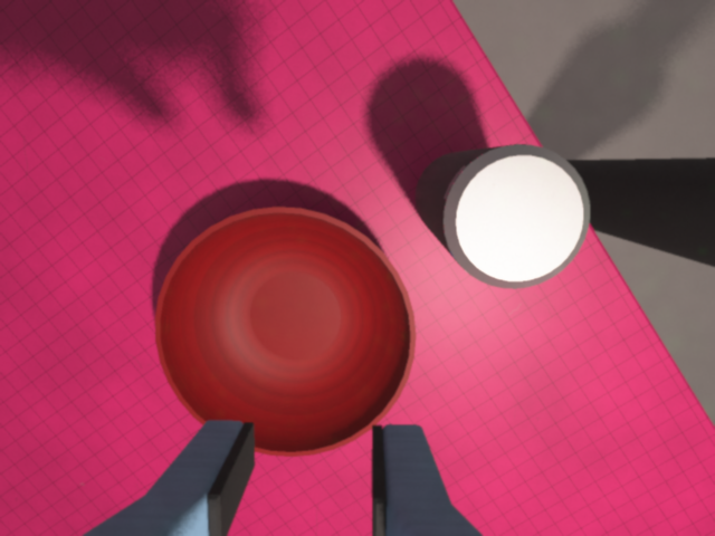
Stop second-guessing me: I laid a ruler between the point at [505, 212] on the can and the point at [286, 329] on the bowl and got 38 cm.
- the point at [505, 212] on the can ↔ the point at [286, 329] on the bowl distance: 38 cm
